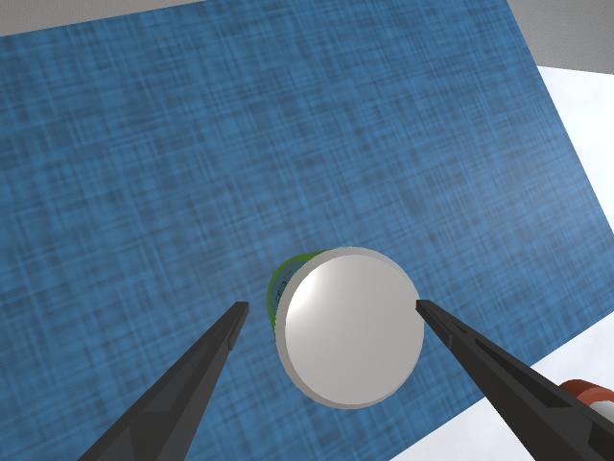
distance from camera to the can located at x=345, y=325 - 0.12 meters.
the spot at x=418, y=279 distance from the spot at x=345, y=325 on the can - 0.157 meters.
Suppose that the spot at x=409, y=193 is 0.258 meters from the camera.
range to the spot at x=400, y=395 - 0.233 meters.
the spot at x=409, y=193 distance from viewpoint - 0.258 meters.
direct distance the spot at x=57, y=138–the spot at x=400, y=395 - 0.353 meters.
